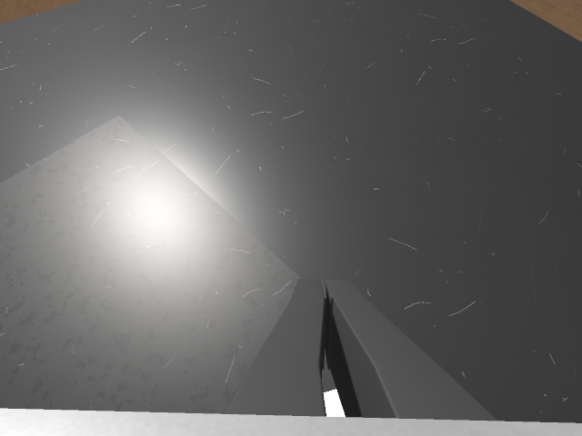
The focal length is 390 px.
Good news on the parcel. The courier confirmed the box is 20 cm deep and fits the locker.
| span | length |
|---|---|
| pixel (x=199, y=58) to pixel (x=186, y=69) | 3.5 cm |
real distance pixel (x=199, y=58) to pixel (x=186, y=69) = 3.5 cm
